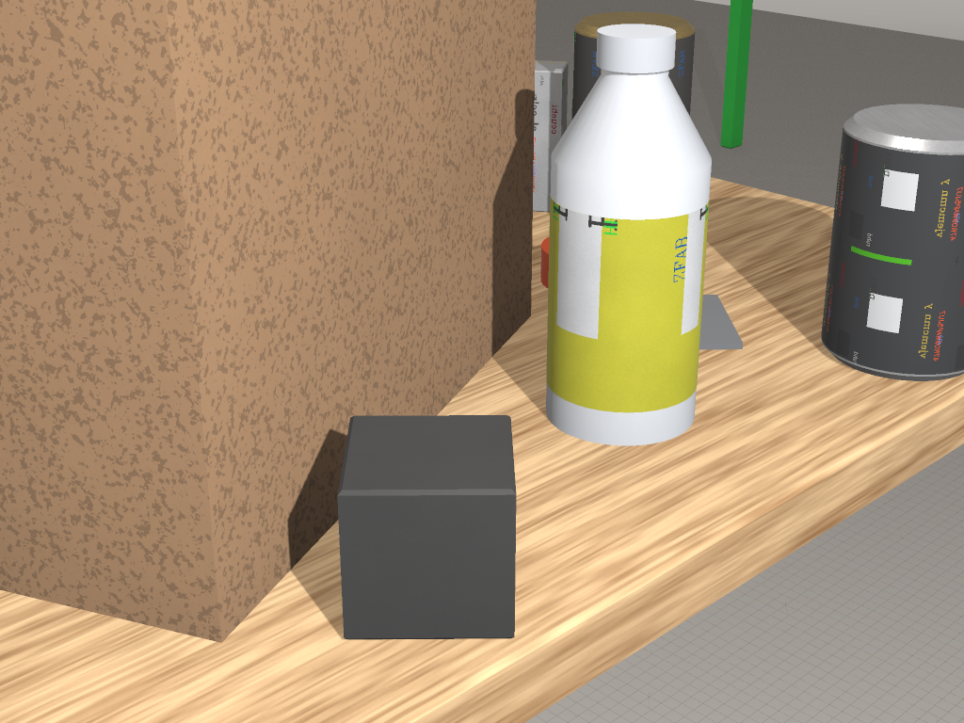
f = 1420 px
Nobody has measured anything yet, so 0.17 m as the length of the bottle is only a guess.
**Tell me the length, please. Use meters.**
Approximately 0.167 m.

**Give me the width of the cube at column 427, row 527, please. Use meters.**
Approximately 0.054 m.

